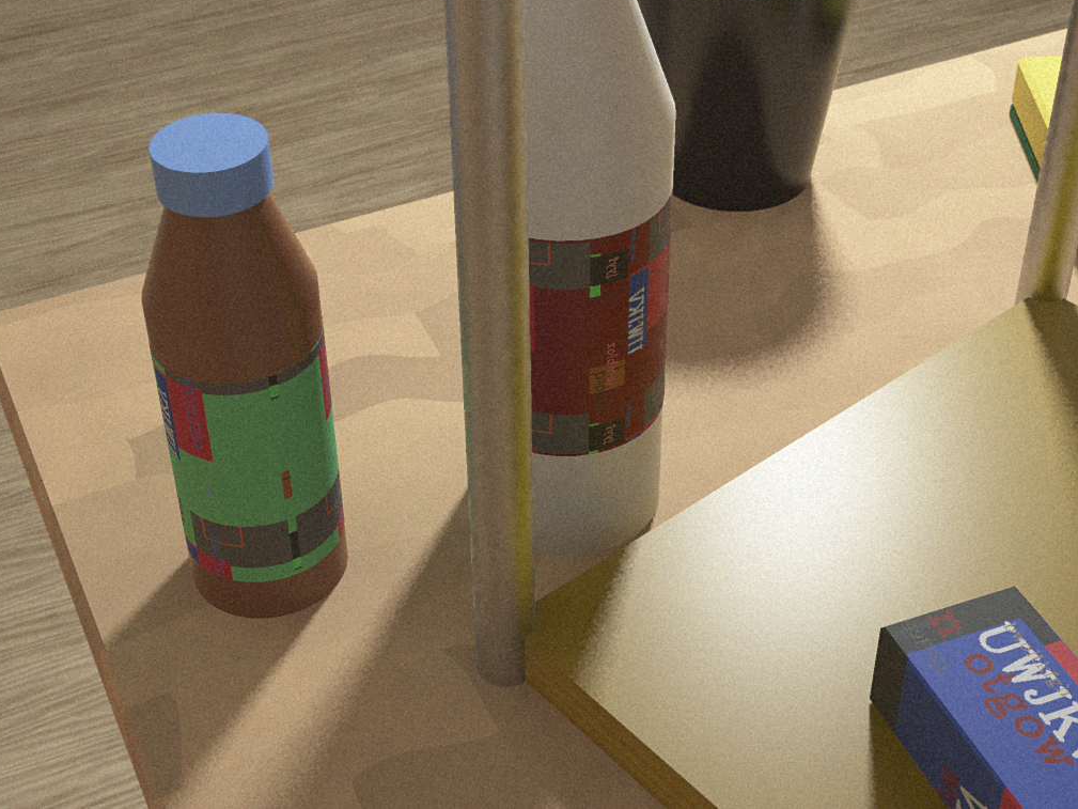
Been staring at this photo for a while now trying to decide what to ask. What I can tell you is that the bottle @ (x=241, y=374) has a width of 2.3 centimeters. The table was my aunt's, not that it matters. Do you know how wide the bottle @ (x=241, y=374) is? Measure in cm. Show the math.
Physical size = 2.3 cm (given)
So the width is 2.3 cm.
